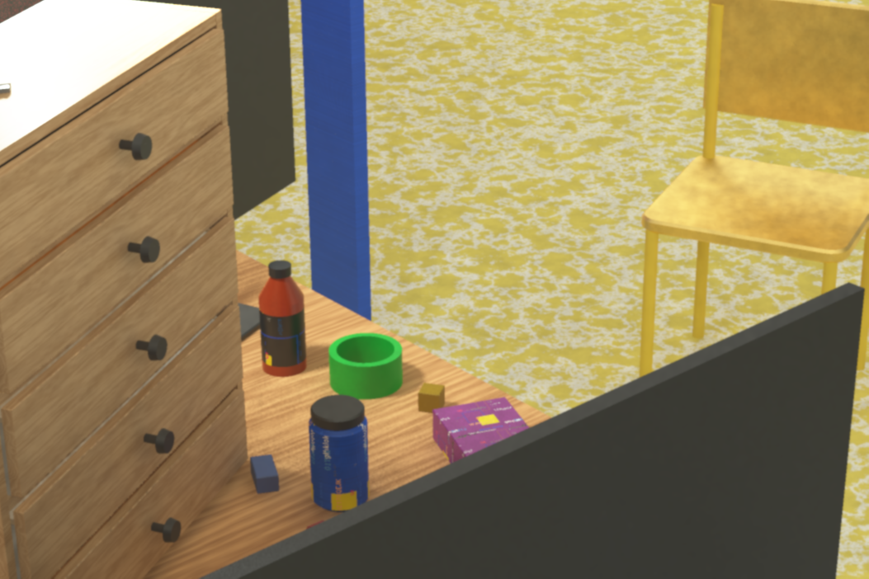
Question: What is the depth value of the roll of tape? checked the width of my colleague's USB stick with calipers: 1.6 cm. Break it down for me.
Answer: Actual size ≈ 9.3 cm
Endpoints: (329, 366), (402, 366)
Apparent size = 402 − 329 = 73 px
Focal length ≈ 1840 px
Distance = focal length × actual size ÷ apparent size = 1840 × 9.3 ÷ 73 = 234.4 cm
